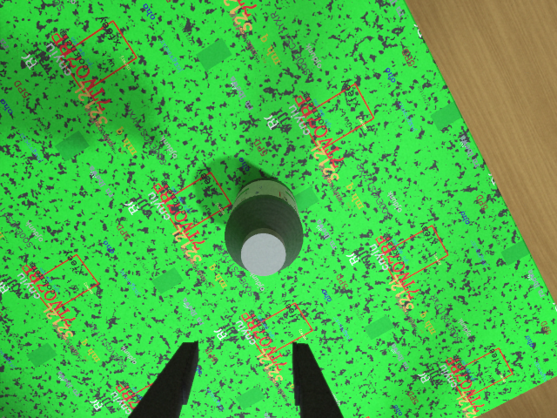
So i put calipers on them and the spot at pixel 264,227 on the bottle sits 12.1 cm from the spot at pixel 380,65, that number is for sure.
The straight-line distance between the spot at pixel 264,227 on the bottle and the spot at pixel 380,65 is 12.1 cm.
